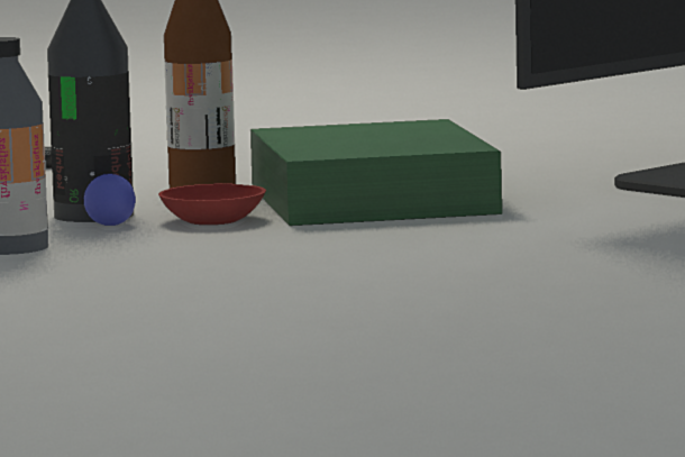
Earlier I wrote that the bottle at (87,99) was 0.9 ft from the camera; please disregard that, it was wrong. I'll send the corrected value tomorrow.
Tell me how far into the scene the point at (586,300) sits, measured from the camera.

7.2 ft or so.

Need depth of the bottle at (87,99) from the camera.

It's roughly 8.4 ft from the lens.

